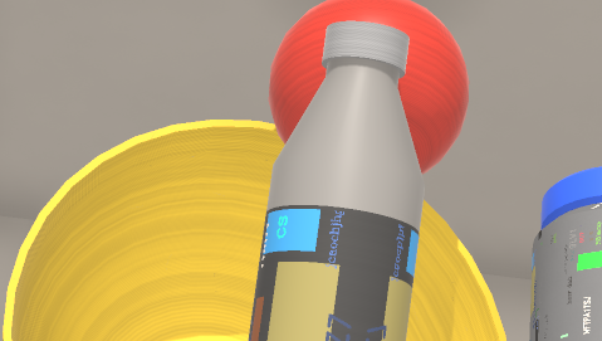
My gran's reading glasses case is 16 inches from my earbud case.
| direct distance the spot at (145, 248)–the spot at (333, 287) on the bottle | 6.3 inches |
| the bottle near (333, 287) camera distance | 35.6 inches |
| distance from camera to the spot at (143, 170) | 40.3 inches |
